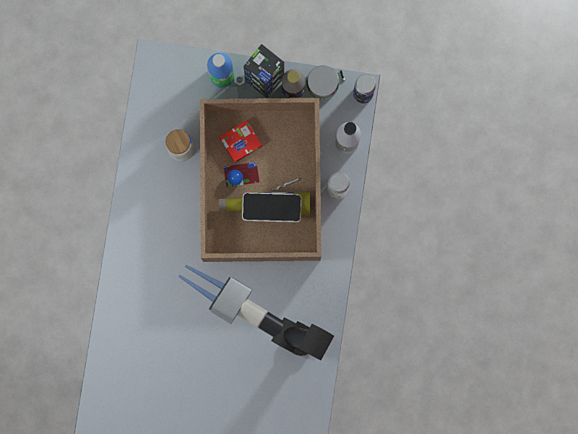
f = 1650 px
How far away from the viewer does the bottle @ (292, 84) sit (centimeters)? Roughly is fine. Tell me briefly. The camera is separated from the bottle @ (292, 84) by 412 cm.
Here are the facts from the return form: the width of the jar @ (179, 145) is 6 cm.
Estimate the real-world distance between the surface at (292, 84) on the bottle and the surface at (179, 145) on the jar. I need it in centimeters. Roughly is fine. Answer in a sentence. The distance from the surface at (292, 84) on the bottle to the surface at (179, 145) on the jar is 30 cm.
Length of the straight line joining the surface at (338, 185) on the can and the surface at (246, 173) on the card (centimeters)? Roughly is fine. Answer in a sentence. As the crow flies, the surface at (338, 185) on the can to the surface at (246, 173) on the card is 25 cm.
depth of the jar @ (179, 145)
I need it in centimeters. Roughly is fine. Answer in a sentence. The camera sees the jar @ (179, 145) at a depth of 381 cm.
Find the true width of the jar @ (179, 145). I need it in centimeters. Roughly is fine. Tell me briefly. Edge to edge, the jar @ (179, 145) spans 6 cm.
